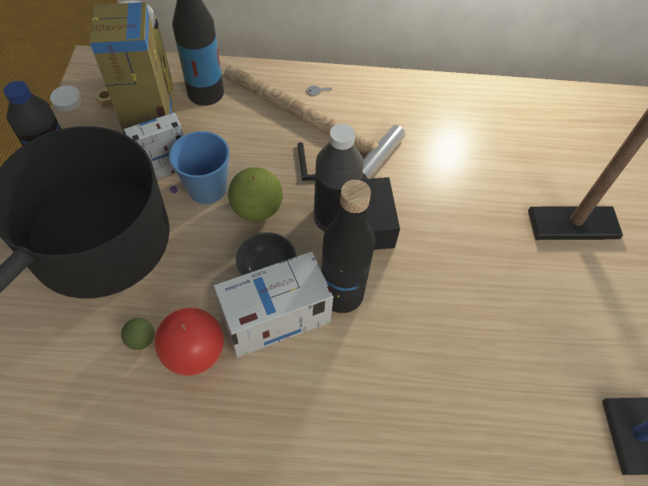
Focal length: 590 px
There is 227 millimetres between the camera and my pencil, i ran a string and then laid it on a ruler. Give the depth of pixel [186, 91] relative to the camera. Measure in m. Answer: 0.978m.
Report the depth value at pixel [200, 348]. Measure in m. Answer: I'd estimate 0.68m.
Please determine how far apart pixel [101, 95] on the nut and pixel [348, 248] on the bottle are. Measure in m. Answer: ~0.551m
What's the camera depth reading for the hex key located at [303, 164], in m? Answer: About 0.898m from the camera.
